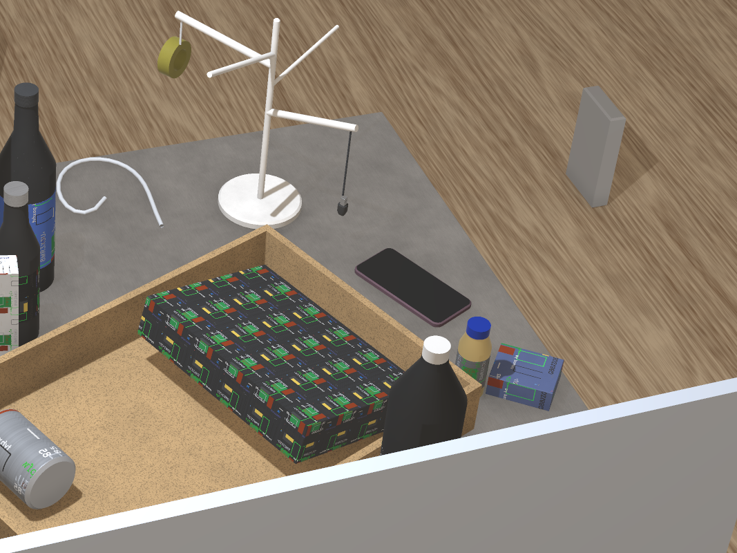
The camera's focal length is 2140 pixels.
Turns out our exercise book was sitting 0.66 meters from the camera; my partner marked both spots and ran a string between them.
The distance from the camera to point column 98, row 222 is 2.95 meters.
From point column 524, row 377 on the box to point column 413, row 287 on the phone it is 0.24 meters.
